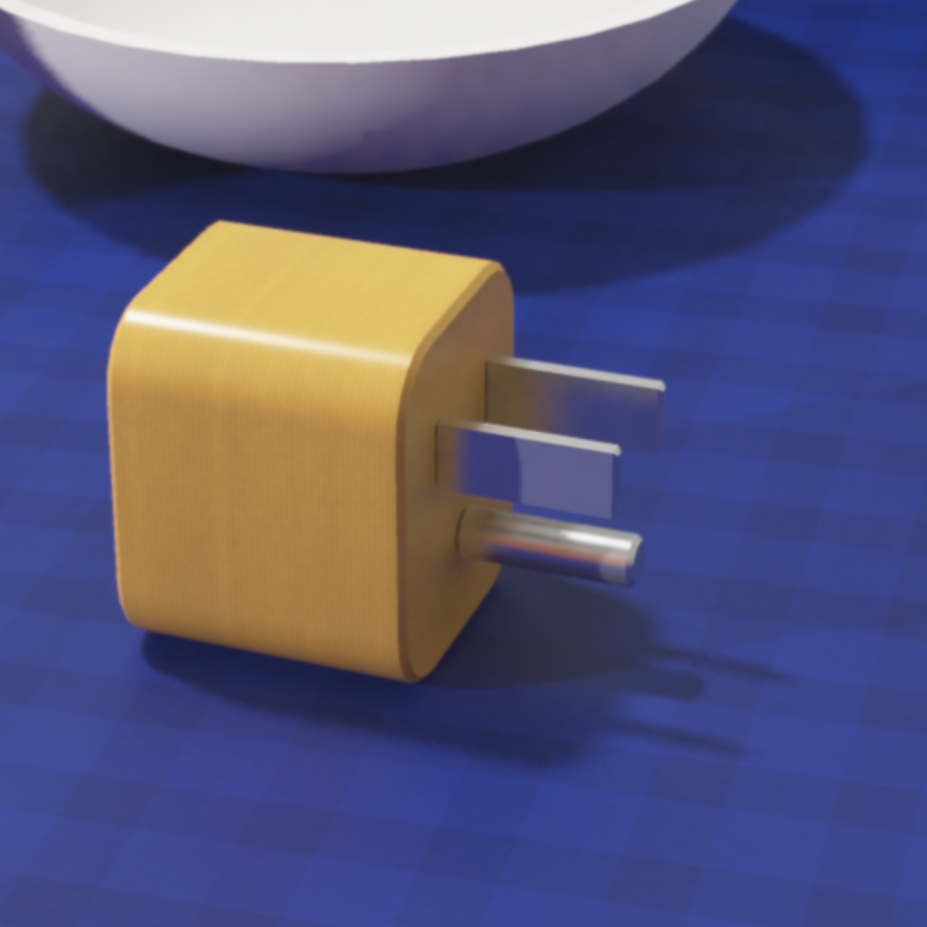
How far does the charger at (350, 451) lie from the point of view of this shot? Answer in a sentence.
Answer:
The distance between the lens and the charger at (350, 451) is 28.6 centimeters.
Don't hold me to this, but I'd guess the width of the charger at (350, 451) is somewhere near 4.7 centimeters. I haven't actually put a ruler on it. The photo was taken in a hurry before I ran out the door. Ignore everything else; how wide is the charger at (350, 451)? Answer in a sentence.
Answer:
The charger at (350, 451) has a width of 4.4 centimeters.
